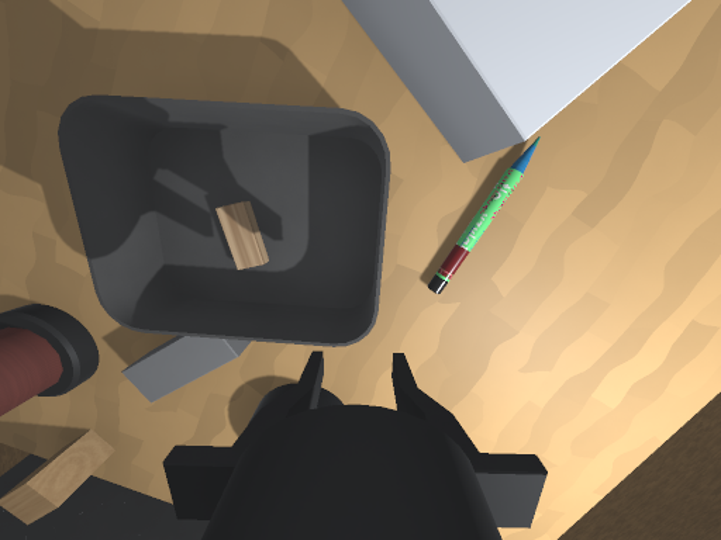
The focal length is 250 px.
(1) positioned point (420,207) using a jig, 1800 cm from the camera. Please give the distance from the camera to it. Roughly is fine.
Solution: It looks closer to 20 cm, so I'd double-check that 1800 cm.
